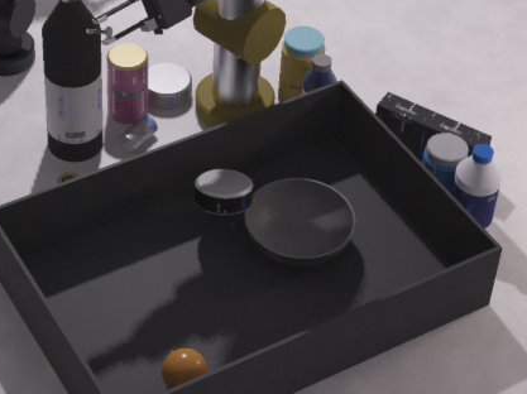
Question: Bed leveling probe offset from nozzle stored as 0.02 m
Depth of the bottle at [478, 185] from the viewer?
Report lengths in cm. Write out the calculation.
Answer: Real size ~ 10.9 cm
Edges: (470, 214), (484, 144)
Size in pixels = sqrt((484 - 470)**2 + (214 - 144)**2) = 71 px
Focal length ~ 1520 px
Depth = focal length * real size / size in pixels = 1520 * 10.9 / 71 = 233.4 cm
